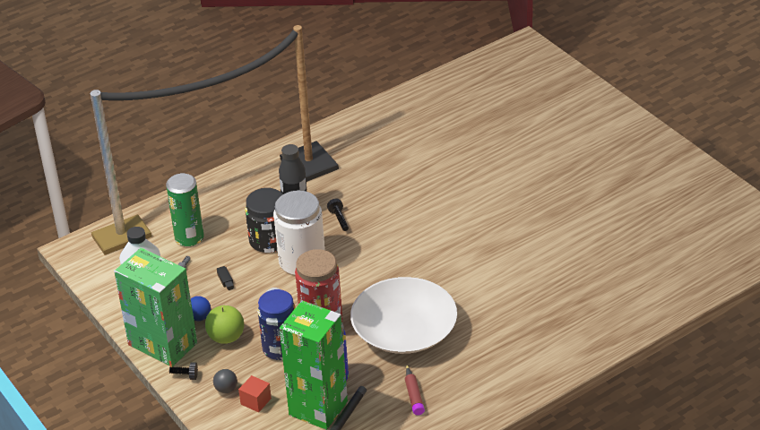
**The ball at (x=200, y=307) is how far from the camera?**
2.9 m

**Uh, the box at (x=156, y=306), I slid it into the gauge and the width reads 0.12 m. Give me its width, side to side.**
0.12 m

